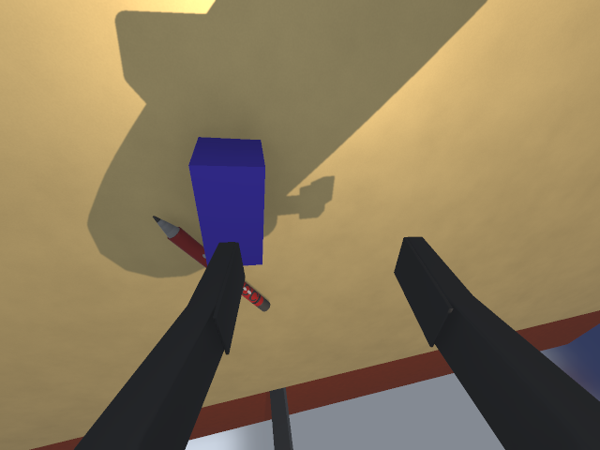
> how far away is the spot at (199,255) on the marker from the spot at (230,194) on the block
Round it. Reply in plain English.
The straight-line distance between the spot at (230,194) on the block and the spot at (199,255) on the marker is 8 cm.
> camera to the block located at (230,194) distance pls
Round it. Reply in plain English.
The block located at (230,194) sits 13 cm from the camera.
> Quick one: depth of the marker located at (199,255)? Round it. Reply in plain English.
The camera depth at the marker located at (199,255) is 18 cm.
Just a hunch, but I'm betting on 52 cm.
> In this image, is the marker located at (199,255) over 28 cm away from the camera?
No
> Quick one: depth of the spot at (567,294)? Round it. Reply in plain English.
The range from the camera to the spot at (567,294) is 41 cm.
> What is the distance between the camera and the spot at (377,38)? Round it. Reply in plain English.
The depth of the spot at (377,38) is 12 cm.
